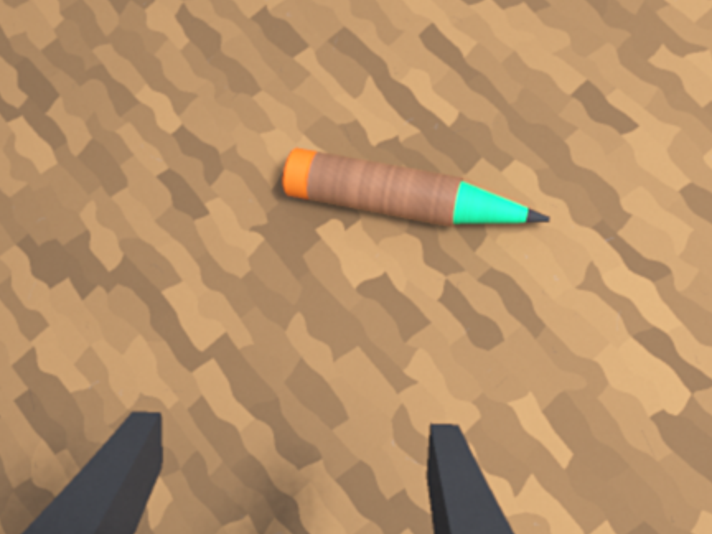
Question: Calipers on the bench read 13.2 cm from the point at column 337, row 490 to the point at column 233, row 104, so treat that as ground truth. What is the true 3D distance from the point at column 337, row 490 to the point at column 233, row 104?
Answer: I get 13.2 cm.

